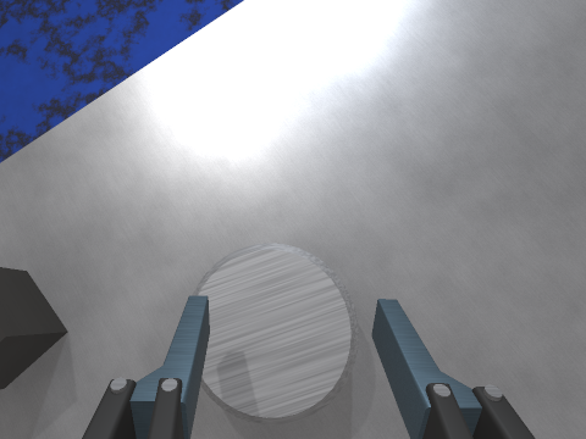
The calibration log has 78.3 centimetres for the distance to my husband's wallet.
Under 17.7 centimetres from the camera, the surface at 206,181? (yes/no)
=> no
